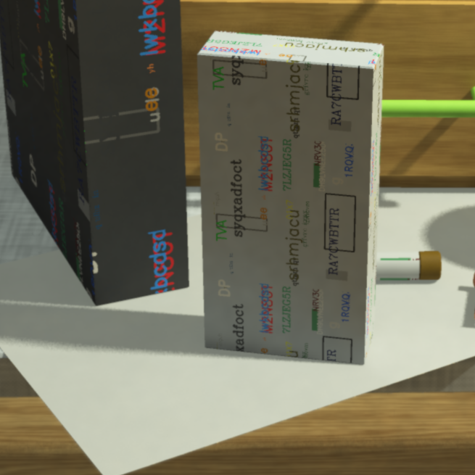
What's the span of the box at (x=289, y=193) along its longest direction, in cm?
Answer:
17.8 centimetres
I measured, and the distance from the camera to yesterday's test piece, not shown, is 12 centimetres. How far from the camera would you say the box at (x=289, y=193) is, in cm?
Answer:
77.8 centimetres
